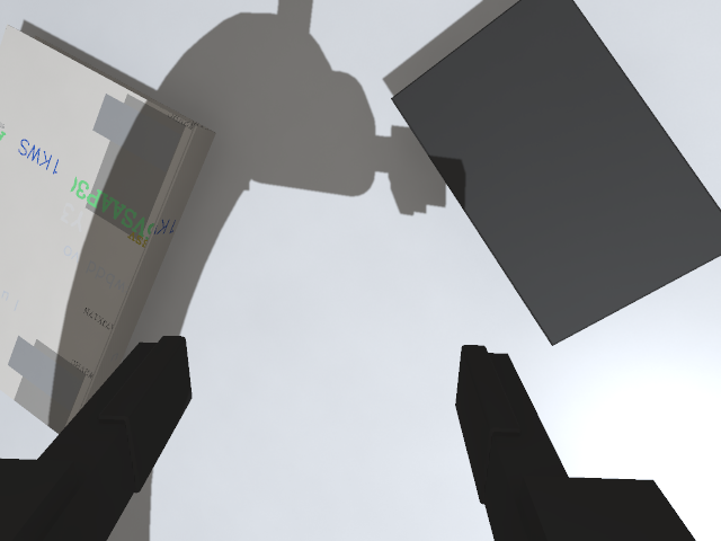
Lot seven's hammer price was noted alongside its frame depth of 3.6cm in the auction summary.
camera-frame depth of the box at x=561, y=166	18.8cm.
